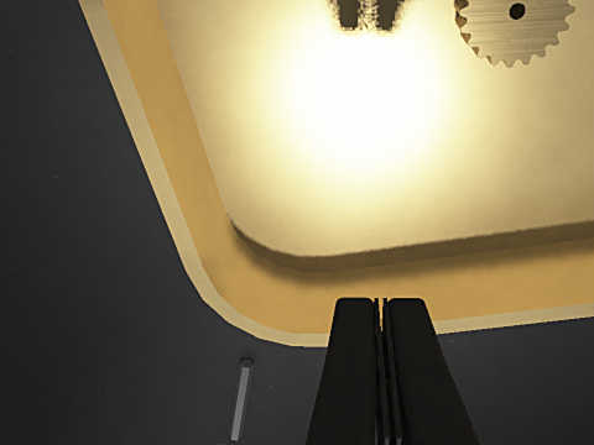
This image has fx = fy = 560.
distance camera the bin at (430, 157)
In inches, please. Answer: approx. 10 inches
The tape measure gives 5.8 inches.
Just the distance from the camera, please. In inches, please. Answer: 5.8 inches
